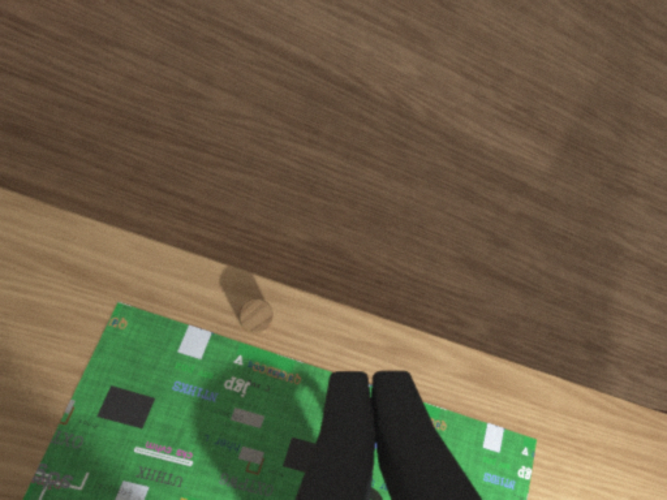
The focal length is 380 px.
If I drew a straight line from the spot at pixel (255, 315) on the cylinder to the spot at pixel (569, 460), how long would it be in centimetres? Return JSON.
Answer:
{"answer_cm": 45.6}
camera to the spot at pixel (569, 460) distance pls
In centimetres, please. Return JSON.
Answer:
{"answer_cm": 49.6}
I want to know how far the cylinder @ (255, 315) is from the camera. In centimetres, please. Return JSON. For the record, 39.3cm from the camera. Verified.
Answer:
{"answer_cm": 39.3}
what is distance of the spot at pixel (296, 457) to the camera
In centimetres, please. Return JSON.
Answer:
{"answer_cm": 40.3}
